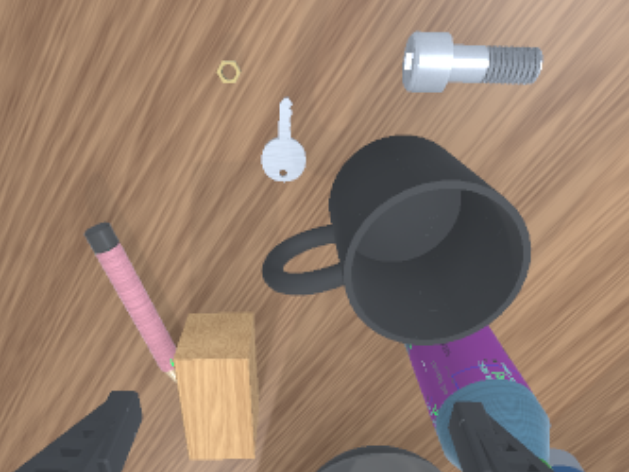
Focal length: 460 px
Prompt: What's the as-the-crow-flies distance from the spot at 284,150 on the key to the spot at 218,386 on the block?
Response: 12.9 cm

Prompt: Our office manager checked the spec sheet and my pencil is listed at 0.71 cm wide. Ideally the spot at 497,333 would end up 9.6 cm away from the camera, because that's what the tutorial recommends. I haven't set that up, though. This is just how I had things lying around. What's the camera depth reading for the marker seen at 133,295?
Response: 25.4 cm

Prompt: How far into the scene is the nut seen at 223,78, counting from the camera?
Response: 21.9 cm

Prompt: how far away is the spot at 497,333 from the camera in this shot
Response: 29.3 cm

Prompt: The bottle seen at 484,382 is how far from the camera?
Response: 21.6 cm

